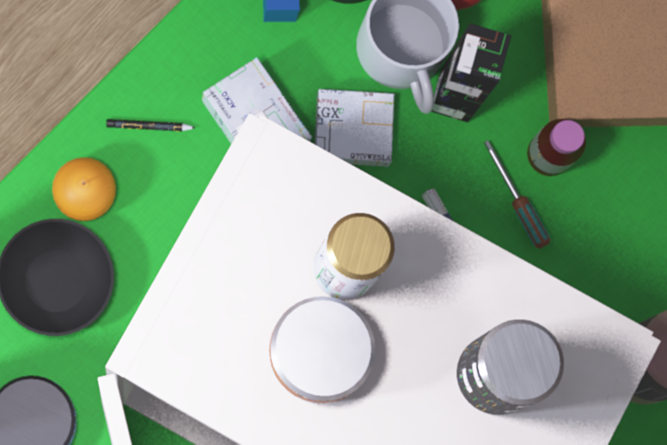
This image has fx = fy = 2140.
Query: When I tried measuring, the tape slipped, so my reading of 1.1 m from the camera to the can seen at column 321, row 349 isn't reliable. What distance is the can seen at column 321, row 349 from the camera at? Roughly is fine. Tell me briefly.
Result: Estimated at 1.7 m.
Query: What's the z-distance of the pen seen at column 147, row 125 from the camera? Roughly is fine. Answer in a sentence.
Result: It's 2.1 m away.
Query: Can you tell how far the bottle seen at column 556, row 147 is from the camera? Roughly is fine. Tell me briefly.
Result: Estimated at 2 m.
